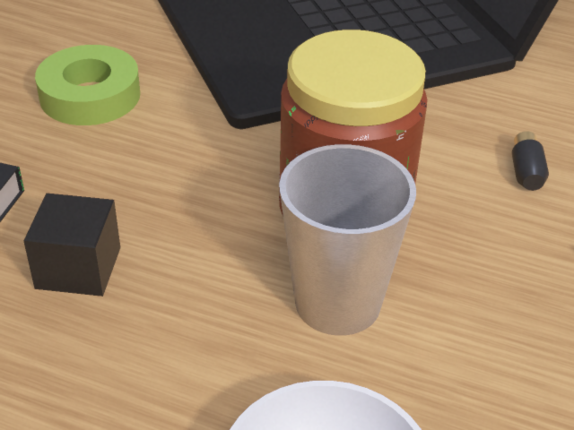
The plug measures 0.7 inches across.
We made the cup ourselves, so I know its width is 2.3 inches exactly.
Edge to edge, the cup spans 2.3 inches.
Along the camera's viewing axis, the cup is 17.9 inches out.
